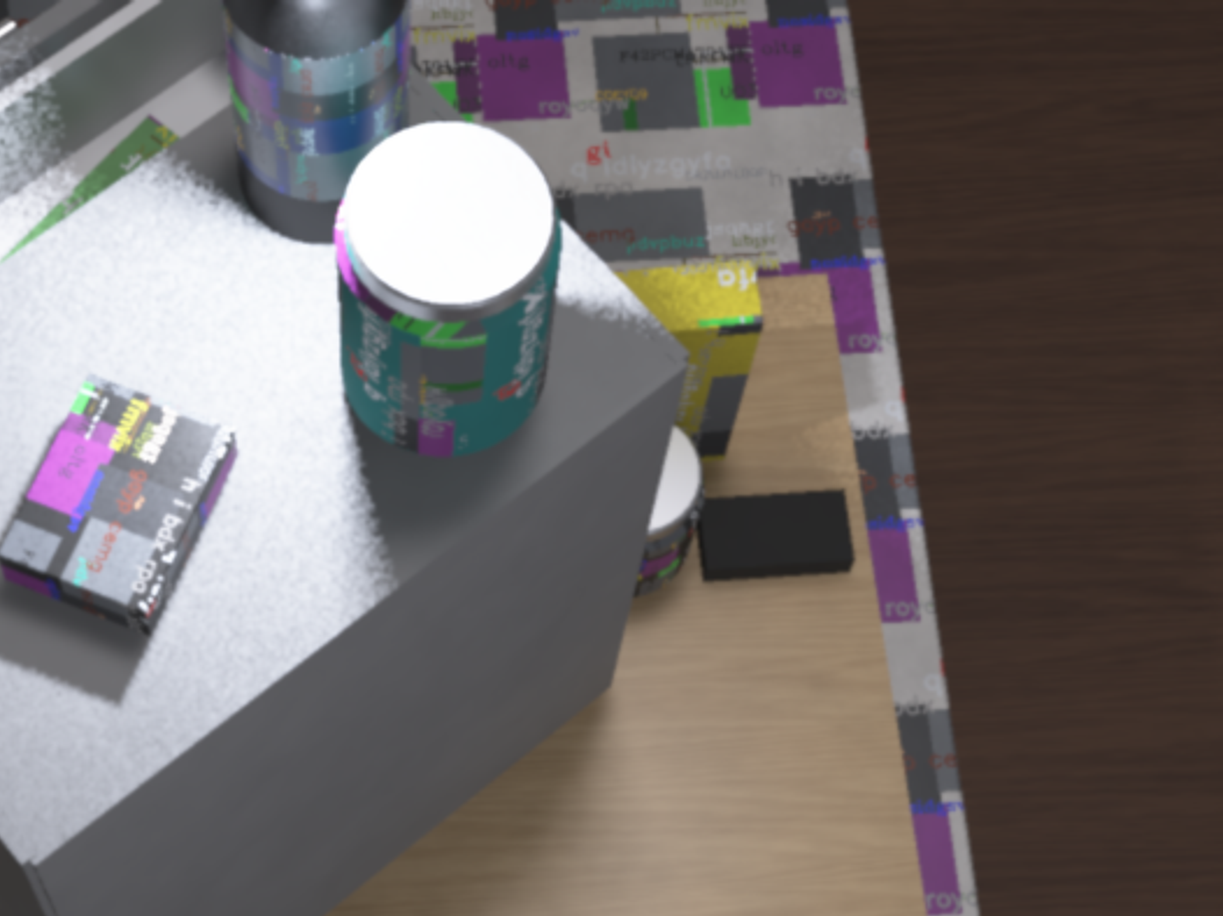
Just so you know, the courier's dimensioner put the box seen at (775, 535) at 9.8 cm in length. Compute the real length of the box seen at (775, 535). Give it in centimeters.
The span of the box seen at (775, 535) along its longest direction is 9.8 cm.
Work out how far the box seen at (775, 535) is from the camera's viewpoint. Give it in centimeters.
The range from the camera to the box seen at (775, 535) is 172.1 cm.
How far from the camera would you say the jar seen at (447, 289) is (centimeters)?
Along the camera's viewing axis, the jar seen at (447, 289) is 112 cm out.
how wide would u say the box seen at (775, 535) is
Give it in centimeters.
The true width of the box seen at (775, 535) is 5.5 cm.
